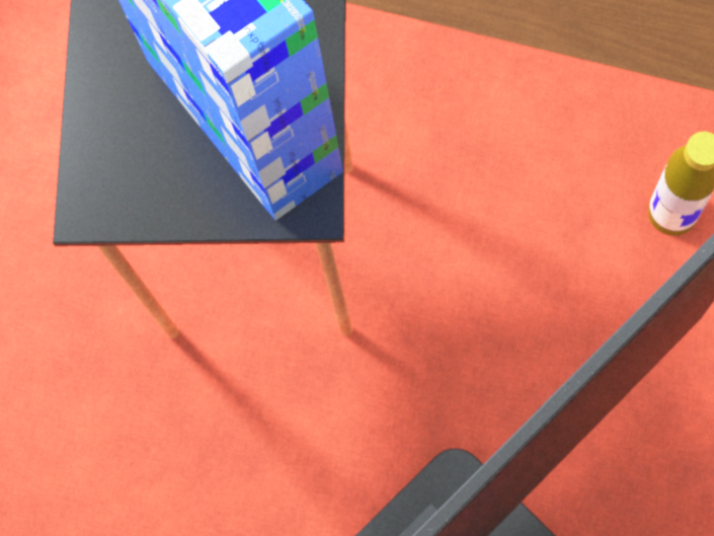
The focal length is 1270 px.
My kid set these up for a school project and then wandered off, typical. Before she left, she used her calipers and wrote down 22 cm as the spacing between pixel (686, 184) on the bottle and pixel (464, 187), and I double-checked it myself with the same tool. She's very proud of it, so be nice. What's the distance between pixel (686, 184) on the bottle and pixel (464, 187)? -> 22 cm
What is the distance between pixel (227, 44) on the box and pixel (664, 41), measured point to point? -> 158.4 cm
